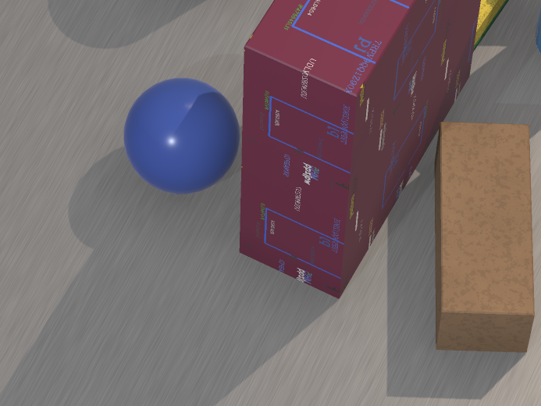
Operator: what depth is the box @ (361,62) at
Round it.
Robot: ~1.4 m
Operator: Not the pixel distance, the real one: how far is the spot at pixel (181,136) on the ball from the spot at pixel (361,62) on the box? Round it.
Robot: ~0.2 m
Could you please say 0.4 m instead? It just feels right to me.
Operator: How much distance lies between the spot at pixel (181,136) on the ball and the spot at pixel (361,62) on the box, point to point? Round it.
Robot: ~0.2 m
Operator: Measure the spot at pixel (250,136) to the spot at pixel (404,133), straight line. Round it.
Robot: ~0.1 m
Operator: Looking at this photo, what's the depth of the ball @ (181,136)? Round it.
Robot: ~1.6 m
